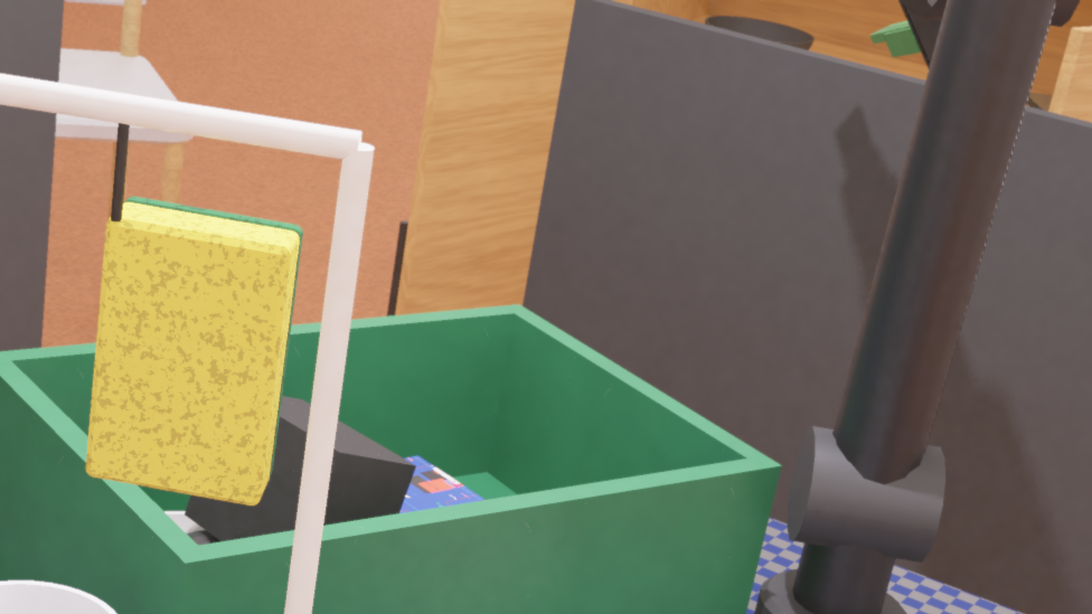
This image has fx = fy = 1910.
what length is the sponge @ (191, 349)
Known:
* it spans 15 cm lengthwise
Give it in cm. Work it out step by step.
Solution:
True size ≈ 15.0 cm (from the question)
So the length is 15.0 cm.
